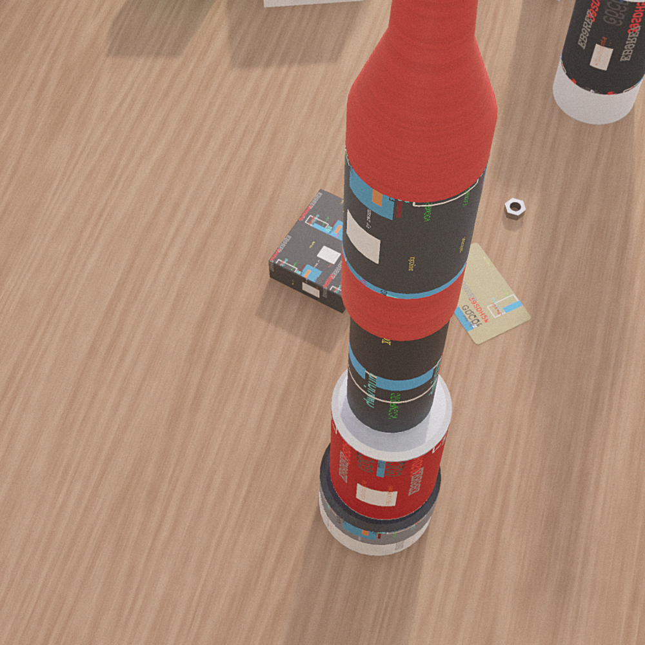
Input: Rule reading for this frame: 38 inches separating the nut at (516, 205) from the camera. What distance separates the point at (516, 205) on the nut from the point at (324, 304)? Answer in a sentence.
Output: The segment joining the point at (516, 205) on the nut and the point at (324, 304) has a length of 8 inches.
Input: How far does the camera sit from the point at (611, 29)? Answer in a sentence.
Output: Relative to the camera, the point at (611, 29) sits at a depth of 36 inches.
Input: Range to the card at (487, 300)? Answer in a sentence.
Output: The z-distance from the camera to the card at (487, 300) is 36 inches.
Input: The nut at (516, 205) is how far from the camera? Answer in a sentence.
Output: The nut at (516, 205) is at a depth of 38 inches.
